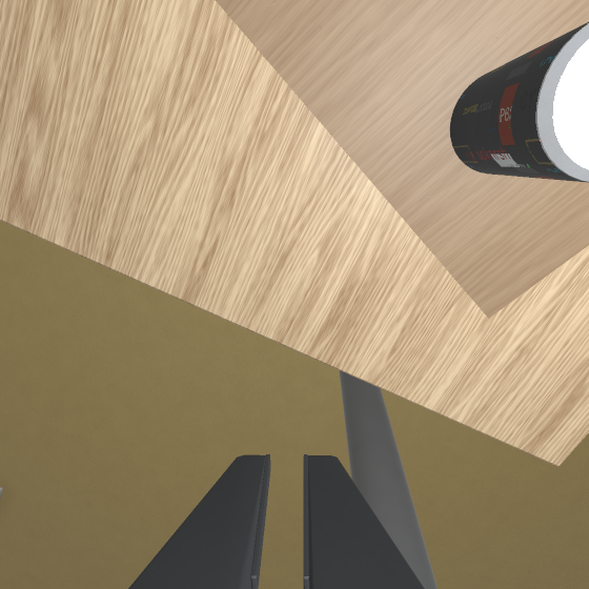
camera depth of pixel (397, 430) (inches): 47
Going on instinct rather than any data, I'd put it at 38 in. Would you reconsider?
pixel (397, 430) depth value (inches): 47
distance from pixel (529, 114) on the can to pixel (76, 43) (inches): 11.2
